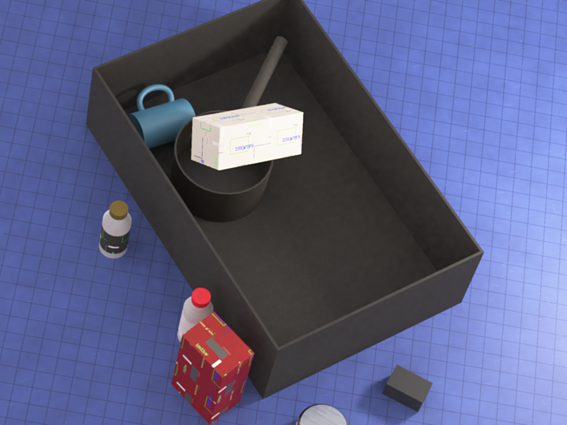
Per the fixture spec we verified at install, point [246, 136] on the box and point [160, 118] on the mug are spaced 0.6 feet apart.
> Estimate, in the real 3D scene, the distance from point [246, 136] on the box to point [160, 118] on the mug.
Between point [246, 136] on the box and point [160, 118] on the mug, the distance is 0.6 feet.
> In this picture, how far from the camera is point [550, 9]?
Point [550, 9] has a depth from the camera of 10.5 feet.
